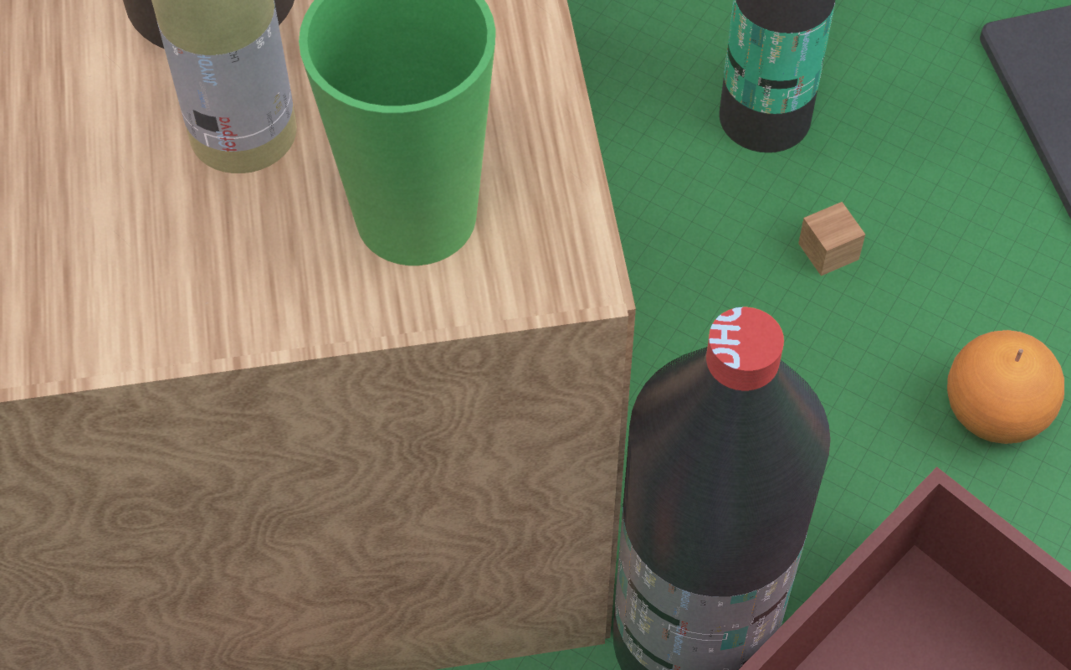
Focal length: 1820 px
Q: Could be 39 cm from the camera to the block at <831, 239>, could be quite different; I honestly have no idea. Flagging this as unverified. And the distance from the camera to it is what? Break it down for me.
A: Real size ≈ 3.8 cm
Edge pixels: (803, 250), (859, 226)
Size in pixels = √((859 - 803)² + (250 - 226)²) = 61 px
Depth = focal length · real size / size in pixels = 1820 · 3.8 / 61 = 113.4 cm
